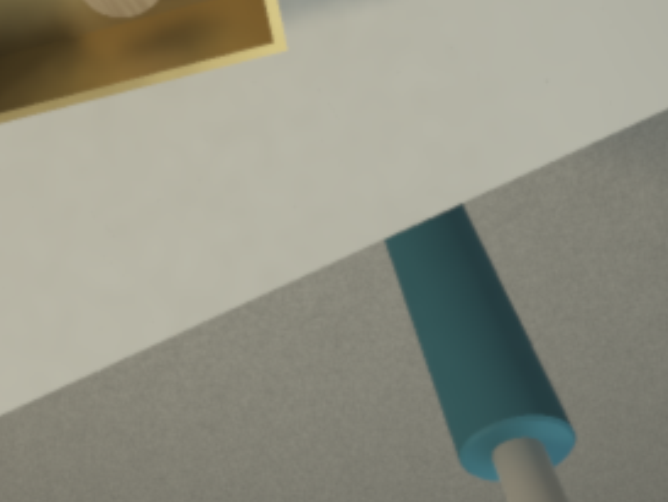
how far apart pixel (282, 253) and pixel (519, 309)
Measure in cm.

Roughly 111.2cm

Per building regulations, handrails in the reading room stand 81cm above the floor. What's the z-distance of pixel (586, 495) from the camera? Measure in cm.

Roughly 204.2cm

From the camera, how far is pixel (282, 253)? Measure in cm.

Roughly 48.1cm

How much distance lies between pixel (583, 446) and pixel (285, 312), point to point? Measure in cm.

Roughly 86.1cm

